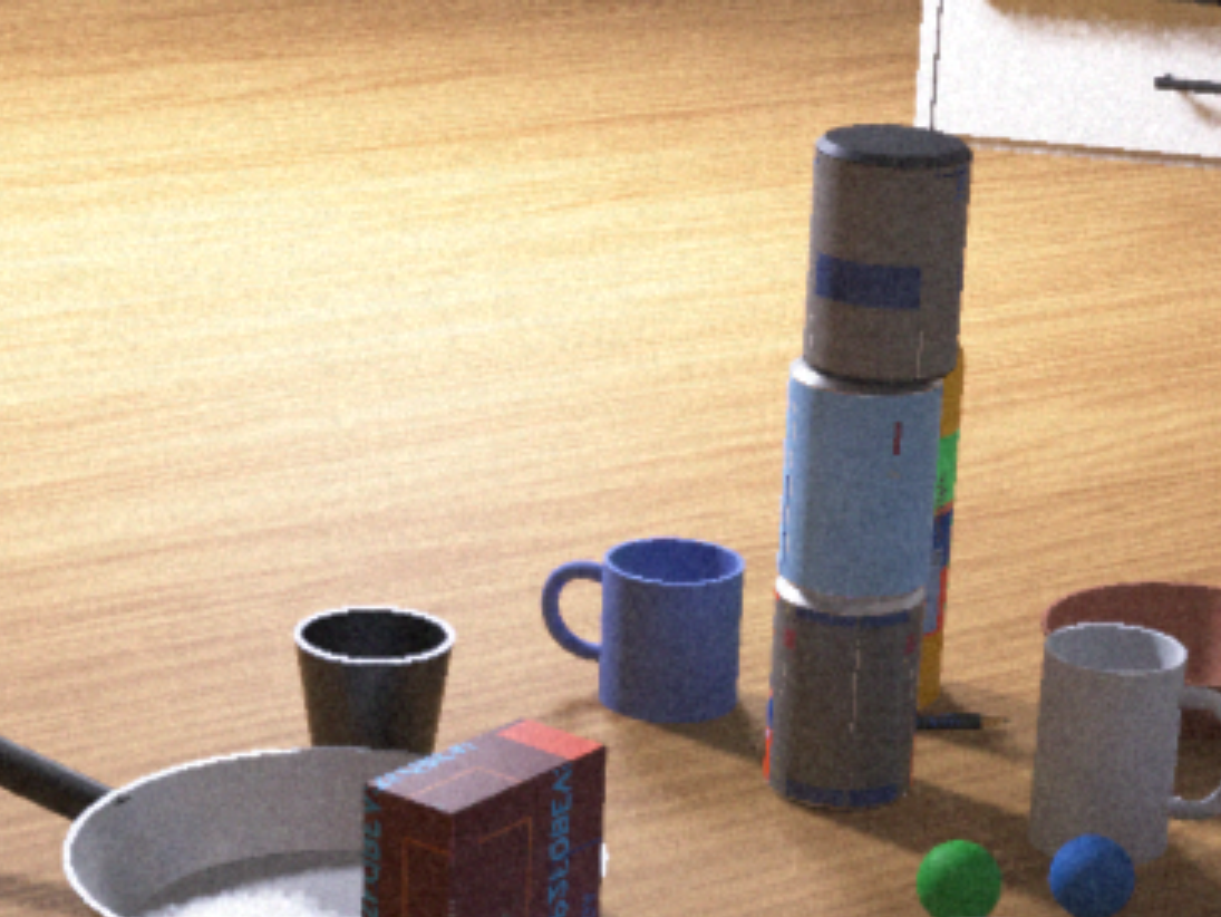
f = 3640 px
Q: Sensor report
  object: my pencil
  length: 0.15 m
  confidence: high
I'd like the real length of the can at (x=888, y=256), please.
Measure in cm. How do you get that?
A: Depth ≈ 170.0 cm
Edge pixels: (879, 386), (895, 126)
Size in pixels = √((895 − 879)² + (386 − 126)²) = 260 px
Real size = depth × size in pixels ÷ focal length = 170.0 × 260 ÷ 3640 = 12.1 cm
